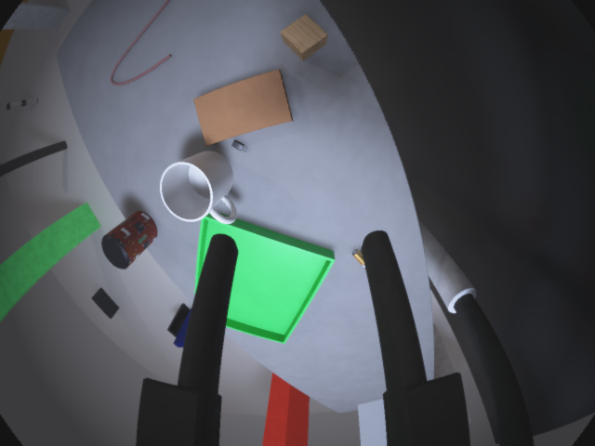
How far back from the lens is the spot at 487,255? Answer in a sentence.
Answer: The distance between the lens and the spot at 487,255 is 18.1 inches.
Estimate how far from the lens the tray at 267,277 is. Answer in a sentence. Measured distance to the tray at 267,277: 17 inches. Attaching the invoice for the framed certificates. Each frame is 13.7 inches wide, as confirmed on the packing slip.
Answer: Seen from the camera, the tray at 267,277 lies at a depth of 17 inches.
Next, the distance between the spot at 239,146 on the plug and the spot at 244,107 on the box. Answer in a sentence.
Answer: As the crow flies, the spot at 239,146 on the plug to the spot at 244,107 on the box is 2.4 inches.
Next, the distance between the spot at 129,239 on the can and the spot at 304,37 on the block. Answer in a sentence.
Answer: The Euclidean distance from the spot at 129,239 on the can to the spot at 304,37 on the block measures 16.5 inches.
